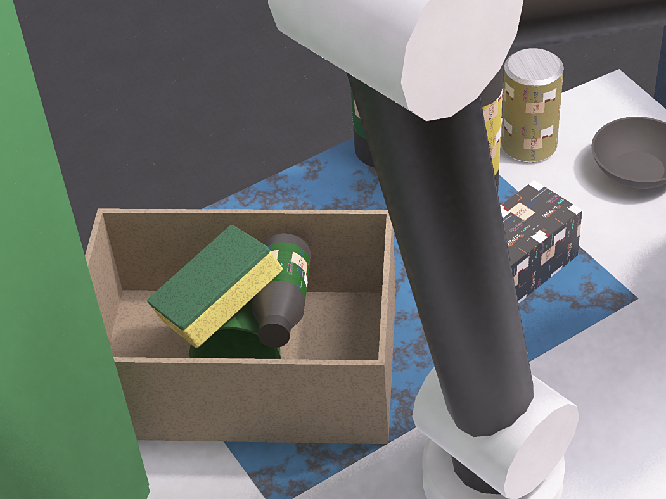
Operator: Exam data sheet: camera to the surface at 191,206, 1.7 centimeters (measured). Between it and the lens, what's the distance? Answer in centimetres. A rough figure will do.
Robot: It looks closer to 240 centimeters, so I'd double-check that 1.7 centimeters.
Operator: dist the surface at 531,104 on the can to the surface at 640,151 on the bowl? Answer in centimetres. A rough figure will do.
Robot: 16 centimeters
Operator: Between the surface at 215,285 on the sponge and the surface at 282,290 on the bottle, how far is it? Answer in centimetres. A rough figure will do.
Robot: 6 centimeters
